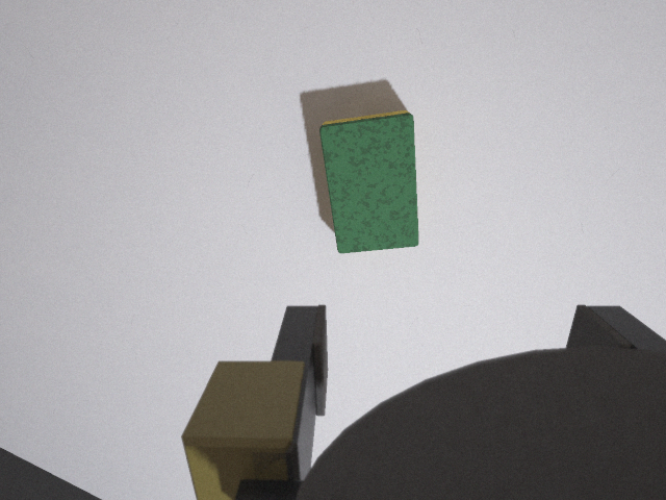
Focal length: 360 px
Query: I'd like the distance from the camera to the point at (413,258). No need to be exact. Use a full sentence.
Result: The distance from the camera to the point at (413,258) is 0.31 meters.
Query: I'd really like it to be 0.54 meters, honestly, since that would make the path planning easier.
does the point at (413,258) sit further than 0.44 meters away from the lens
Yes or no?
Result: no
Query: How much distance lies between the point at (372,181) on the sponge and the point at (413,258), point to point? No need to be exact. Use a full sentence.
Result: The segment joining the point at (372,181) on the sponge and the point at (413,258) has a length of 0.09 meters.
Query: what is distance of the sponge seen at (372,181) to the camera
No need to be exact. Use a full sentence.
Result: In camera coordinates, the sponge seen at (372,181) has a depth of 0.26 meters.
